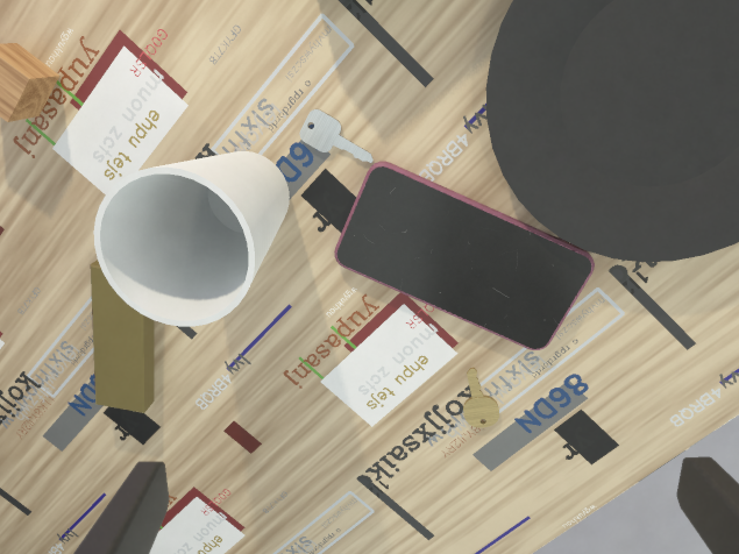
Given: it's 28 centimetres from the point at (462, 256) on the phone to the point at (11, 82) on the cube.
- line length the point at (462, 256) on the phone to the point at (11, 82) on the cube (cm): 28
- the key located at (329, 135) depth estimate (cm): 39
